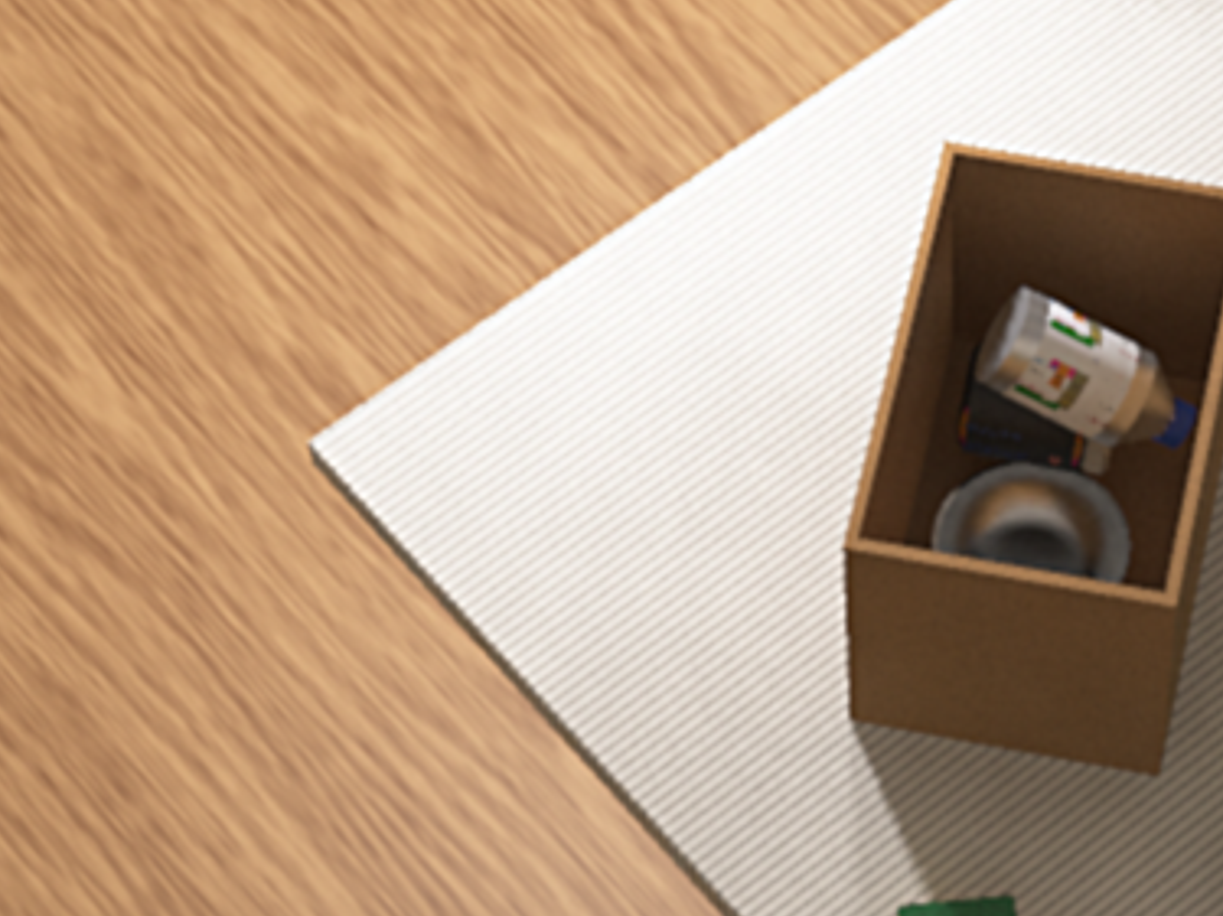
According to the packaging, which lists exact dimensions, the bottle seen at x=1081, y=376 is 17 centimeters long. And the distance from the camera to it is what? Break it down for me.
True size ~ 17.0 cm (given)
Opposite edges: (993, 330), (1187, 430)
Size in pixels = sqrt((1187 - 993)**2 + (430 - 330)**2) = 218 px
Focal length ~ 4390 px
Depth = focal length * true size / size in pixels = 4390 * 17.0 / 218 = 342.3 cm
